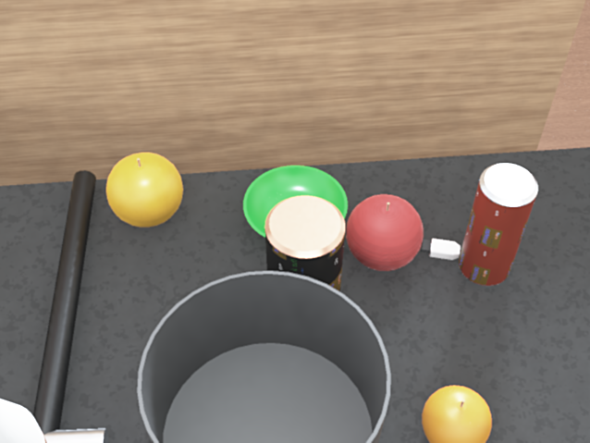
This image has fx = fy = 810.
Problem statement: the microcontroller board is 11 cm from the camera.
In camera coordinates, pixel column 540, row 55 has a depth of 124 cm.
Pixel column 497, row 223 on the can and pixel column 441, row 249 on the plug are 11 cm apart.
